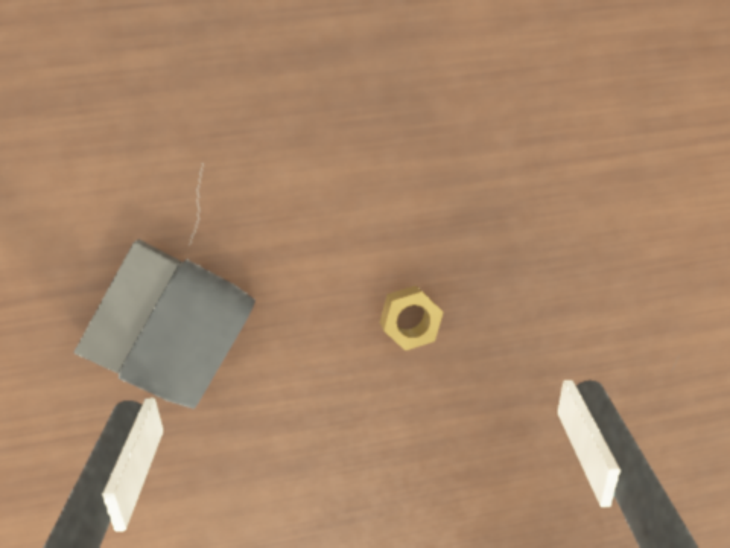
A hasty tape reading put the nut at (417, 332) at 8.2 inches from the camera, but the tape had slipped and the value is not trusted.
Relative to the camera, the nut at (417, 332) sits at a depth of 5.6 inches.
